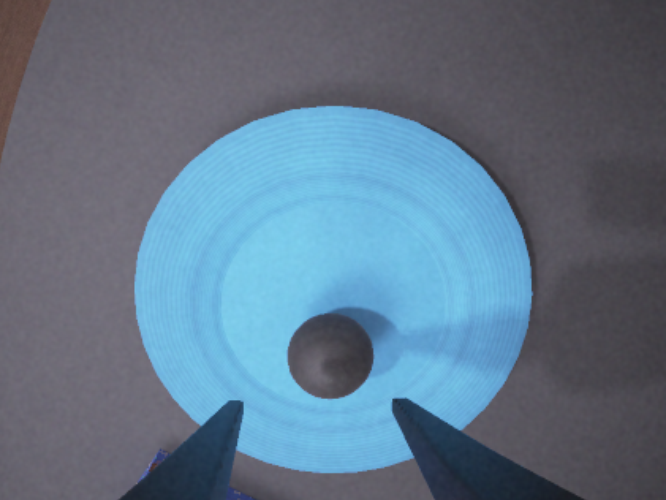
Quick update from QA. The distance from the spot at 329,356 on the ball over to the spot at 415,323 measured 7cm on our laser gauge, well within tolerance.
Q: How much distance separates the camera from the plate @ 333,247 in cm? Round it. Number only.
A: 24
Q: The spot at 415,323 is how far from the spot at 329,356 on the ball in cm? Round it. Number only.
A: 7
